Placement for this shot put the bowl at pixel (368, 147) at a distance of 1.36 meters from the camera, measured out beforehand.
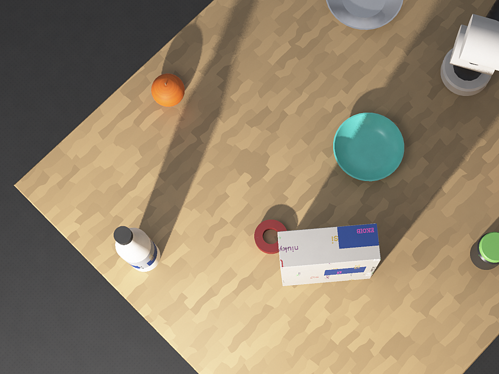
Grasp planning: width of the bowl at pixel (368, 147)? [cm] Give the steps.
Distance ≈ 136.0 cm (as stated)
Edge pixels: (333, 146), (404, 146)
Apparent span = 404 - 333 = 71 px
Focal length ≈ 910 px
True span = distance * apparent span / focal length = 136.0 * 71 / 910 = 10.6 cm
